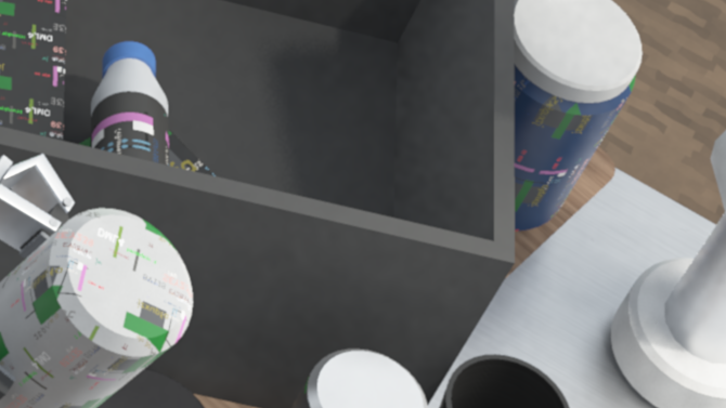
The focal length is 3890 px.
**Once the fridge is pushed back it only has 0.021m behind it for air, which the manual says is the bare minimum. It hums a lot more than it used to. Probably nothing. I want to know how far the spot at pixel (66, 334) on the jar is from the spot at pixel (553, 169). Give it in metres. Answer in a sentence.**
Measured point to point, the spot at pixel (66, 334) on the jar and the spot at pixel (553, 169) are 0.58m apart.

